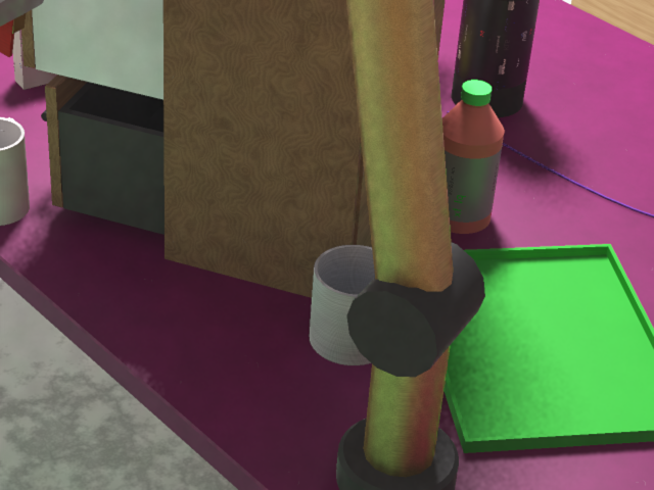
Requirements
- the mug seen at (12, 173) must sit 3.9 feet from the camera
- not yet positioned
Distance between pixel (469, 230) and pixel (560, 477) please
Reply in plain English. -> 1.2 feet or so.
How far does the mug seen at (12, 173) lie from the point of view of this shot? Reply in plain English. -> Somewhere near 4.9 feet.
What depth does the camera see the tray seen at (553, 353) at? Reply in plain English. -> I'd say 4.6 feet.
